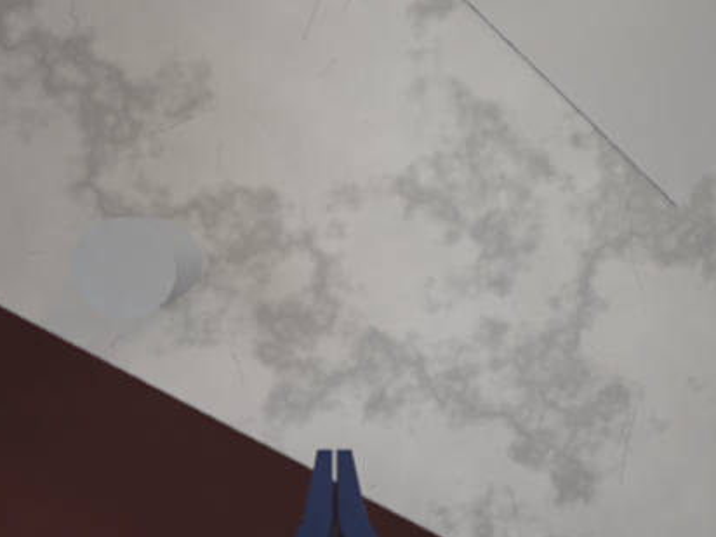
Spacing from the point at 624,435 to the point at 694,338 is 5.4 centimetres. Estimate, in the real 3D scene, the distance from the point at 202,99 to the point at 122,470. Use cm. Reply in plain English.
It comes to 36.6 centimetres.
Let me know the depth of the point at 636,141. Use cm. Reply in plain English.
Depth: 17.4 centimetres.
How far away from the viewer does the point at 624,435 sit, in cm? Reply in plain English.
19.1 centimetres from the camera.
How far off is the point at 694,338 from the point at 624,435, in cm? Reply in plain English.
The stated value is 5.4 centimetres.
